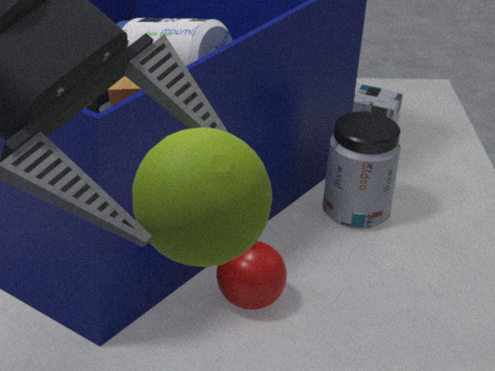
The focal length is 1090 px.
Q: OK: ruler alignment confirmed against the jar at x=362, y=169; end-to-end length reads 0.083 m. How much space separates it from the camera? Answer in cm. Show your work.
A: Physical span ~ 8.3 cm (as stated)
Edge pixels: (355, 227), (369, 112)
Span in the image = sqrt((369 - 355)**2 + (227 - 112)**2) = 116 px
Distance from the camera = focal length * physical span / span in the image = 1090 * 8.3 / 116 = 78.0 cm
